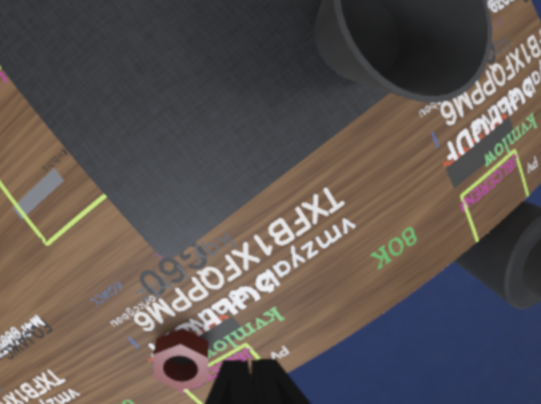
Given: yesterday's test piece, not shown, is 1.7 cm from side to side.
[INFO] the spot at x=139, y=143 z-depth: 21 cm
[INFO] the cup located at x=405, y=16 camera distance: 20 cm
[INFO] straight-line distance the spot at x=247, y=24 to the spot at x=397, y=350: 151 cm
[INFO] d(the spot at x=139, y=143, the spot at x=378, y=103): 15 cm
